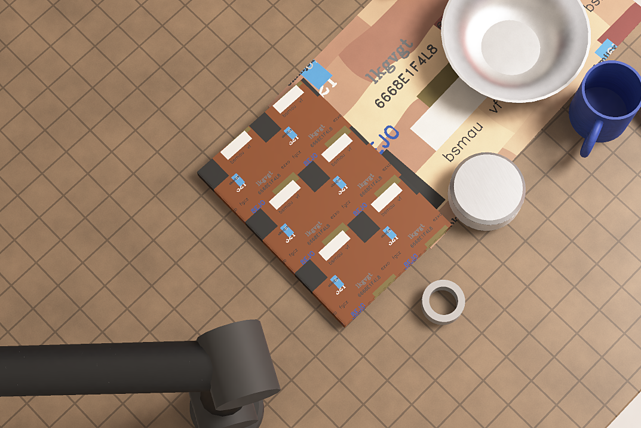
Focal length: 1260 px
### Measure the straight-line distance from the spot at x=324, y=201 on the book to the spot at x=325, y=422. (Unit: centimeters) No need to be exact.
approximately 25 cm

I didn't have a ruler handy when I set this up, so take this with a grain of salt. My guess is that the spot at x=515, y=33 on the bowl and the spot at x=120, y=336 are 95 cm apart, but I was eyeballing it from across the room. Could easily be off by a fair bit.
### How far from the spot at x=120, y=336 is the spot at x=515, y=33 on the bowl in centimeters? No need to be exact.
approximately 58 cm

